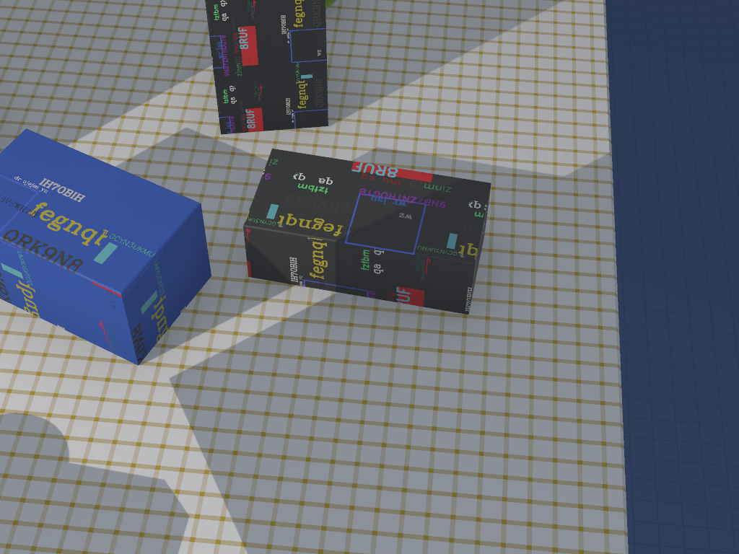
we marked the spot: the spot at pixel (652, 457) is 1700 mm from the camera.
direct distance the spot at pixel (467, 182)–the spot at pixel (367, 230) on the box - 83 mm
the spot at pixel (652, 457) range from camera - 1700 mm
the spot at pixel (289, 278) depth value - 856 mm
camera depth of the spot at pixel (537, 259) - 880 mm
